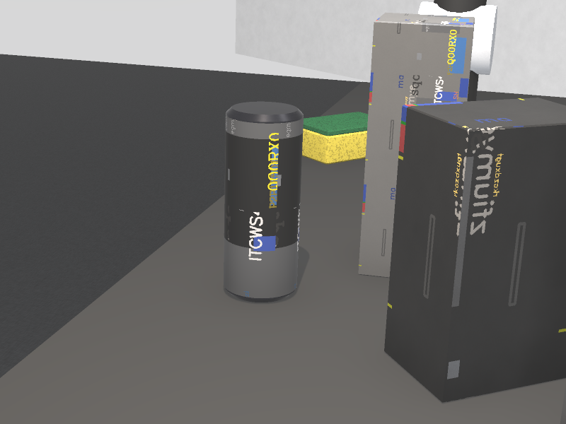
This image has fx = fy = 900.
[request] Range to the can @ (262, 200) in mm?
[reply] 601 millimetres.
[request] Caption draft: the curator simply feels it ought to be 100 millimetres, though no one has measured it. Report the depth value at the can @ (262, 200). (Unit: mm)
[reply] 601 millimetres.
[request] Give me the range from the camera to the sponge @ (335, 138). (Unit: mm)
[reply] 989 millimetres.
